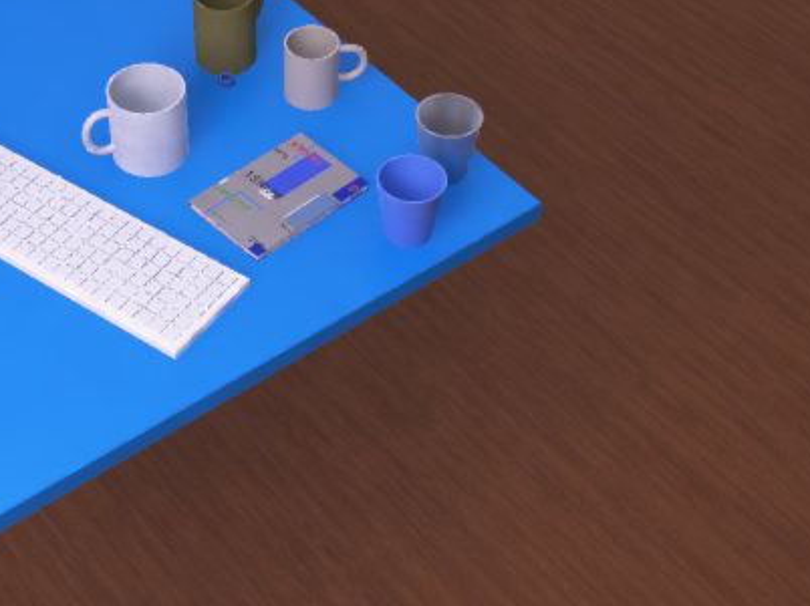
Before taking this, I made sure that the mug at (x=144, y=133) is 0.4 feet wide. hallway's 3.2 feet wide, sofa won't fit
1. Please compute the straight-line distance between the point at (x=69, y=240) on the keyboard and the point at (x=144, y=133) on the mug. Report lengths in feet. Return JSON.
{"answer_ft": 0.6}
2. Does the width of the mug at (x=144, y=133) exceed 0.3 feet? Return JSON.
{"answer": true}
